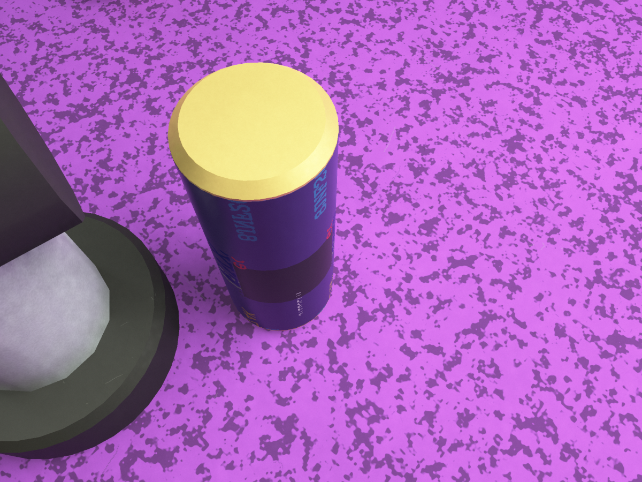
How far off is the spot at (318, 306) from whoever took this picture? Approximately 26.5 cm
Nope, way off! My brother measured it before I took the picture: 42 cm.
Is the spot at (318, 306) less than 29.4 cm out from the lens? No
